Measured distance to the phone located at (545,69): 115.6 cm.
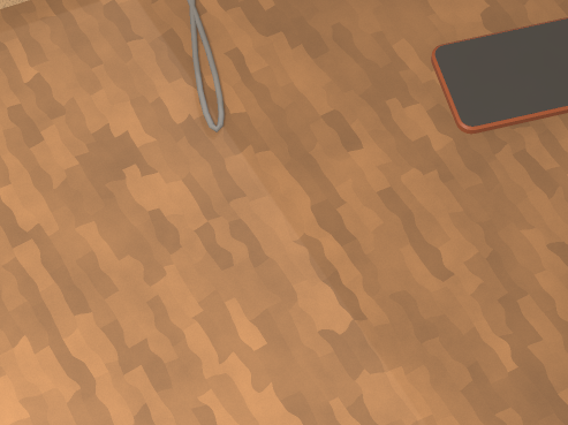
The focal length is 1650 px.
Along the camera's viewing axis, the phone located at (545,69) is 115.6 cm out.
